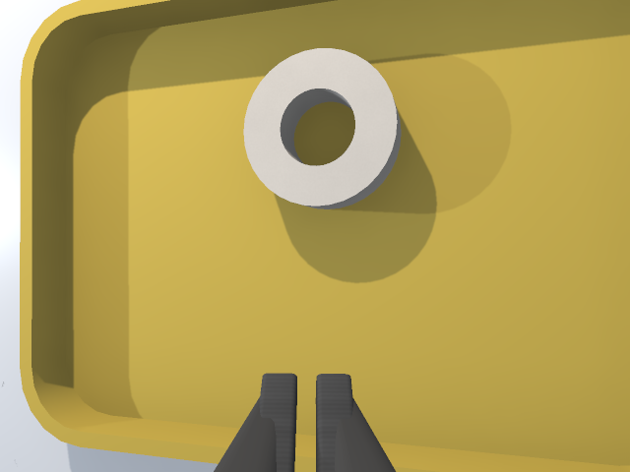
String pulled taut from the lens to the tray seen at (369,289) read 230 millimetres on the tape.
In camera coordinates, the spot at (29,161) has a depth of 256 millimetres.
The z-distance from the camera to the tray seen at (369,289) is 230 millimetres.
